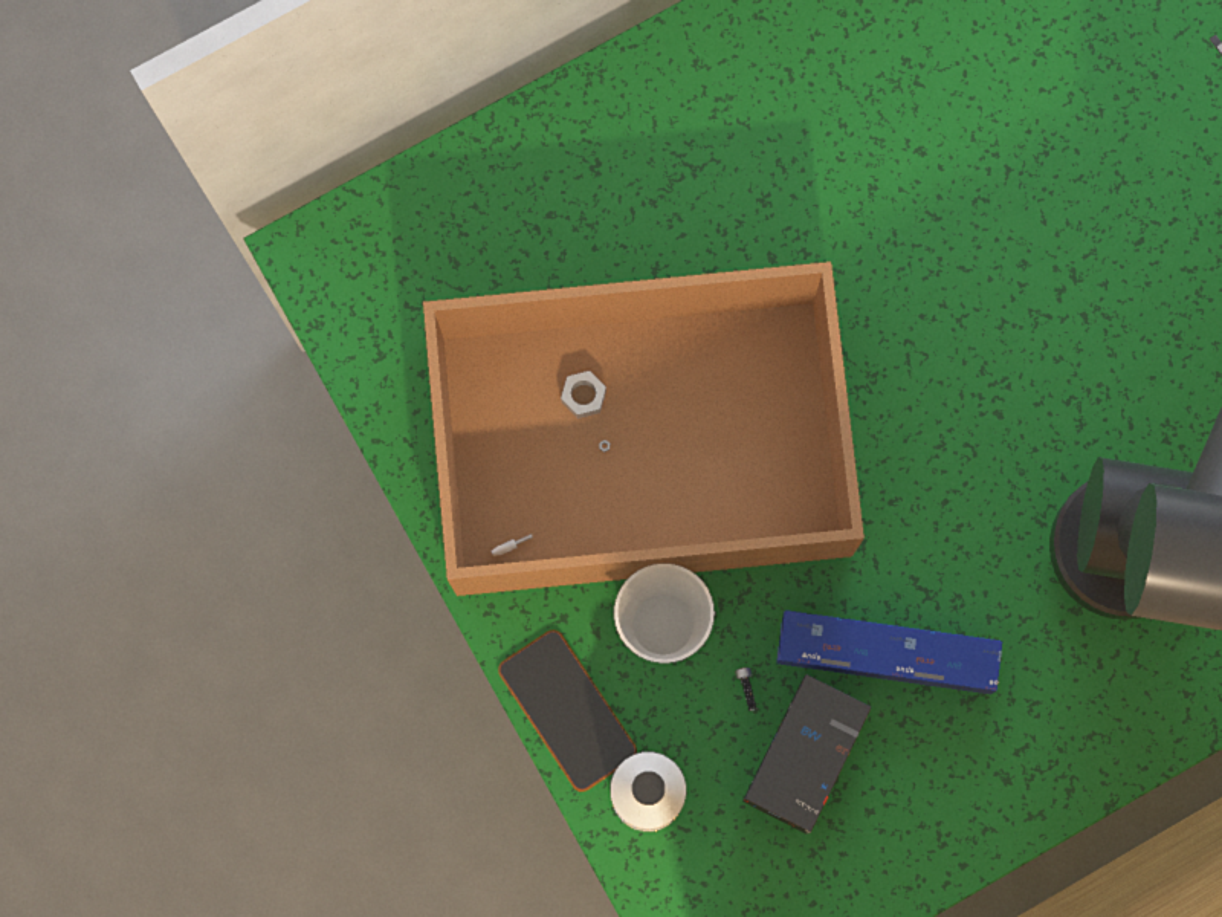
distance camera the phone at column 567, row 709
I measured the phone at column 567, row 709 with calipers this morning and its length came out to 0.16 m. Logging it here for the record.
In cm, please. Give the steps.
True size = 16.0 cm (from the question)
Edge pixels: (525, 647), (609, 774)
Size in the image = sqrt((609 - 525)^2 + (774 - 647)^2) = 152 px
Focal length: about 2380 px
Distance = focal length * true size / size in the image = 2380 * 16.0 / 152 = 250.5 cm
